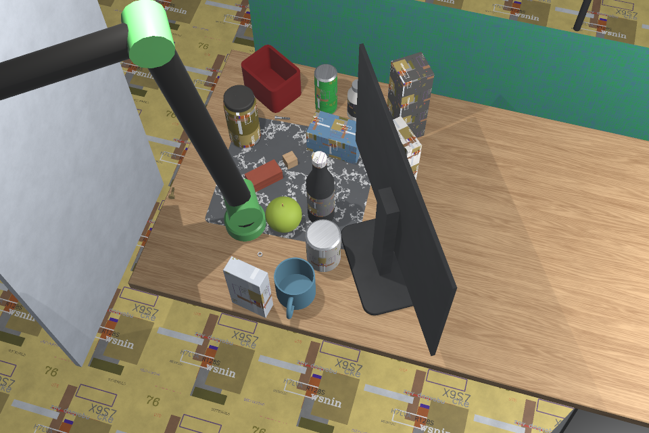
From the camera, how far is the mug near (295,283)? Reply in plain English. Approximately 1708 millimeters.
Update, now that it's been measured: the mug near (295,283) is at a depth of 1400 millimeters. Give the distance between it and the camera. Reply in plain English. 1400 millimeters from the camera.
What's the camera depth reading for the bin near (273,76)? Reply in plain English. The depth is 1625 millimeters.
